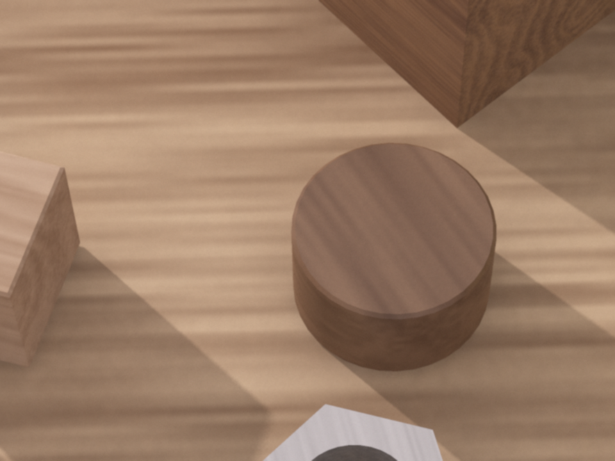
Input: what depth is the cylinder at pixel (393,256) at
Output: 0.432 metres.
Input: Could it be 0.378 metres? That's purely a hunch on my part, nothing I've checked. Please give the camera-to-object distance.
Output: Estimated at 0.432 metres.
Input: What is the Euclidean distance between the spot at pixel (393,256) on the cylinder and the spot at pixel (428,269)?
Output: Close to 0.008 metres.
